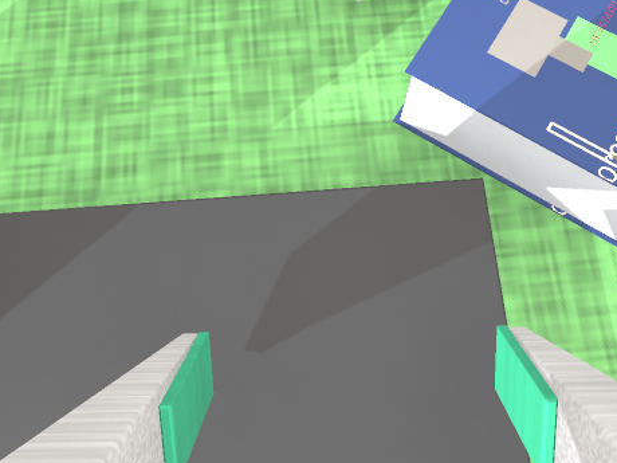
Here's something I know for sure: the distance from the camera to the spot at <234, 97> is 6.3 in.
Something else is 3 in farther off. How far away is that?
9.3 in

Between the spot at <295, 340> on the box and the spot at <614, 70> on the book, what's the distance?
3.8 in

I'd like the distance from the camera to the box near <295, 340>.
4.9 in

